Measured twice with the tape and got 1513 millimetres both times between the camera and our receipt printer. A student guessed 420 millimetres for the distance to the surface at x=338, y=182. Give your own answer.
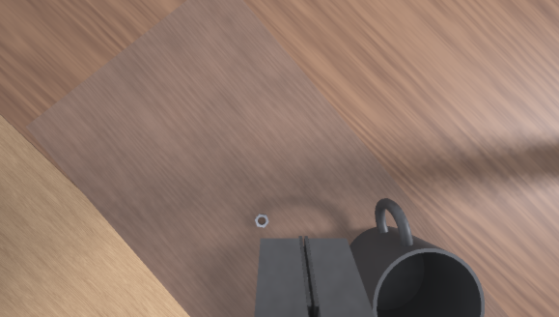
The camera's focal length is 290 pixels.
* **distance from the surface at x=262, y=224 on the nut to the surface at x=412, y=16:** 282 millimetres
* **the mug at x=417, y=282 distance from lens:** 308 millimetres
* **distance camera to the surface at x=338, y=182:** 311 millimetres
